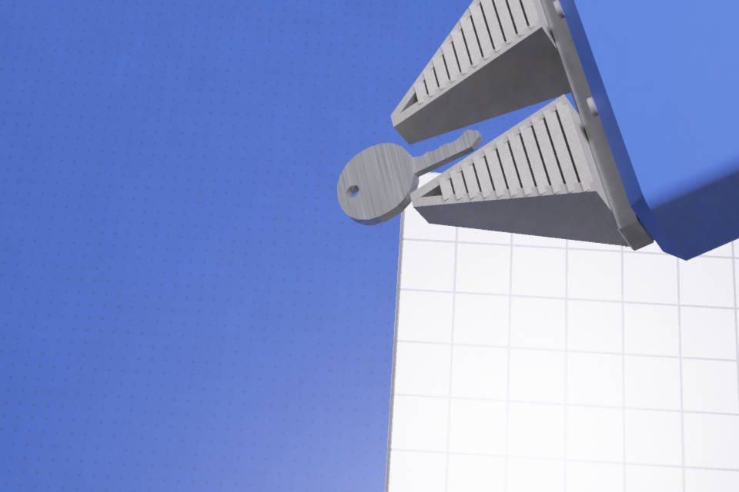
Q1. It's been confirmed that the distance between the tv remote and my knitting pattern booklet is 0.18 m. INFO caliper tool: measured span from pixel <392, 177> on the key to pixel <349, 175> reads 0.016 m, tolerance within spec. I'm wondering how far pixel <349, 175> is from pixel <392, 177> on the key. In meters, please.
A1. 0.016 m

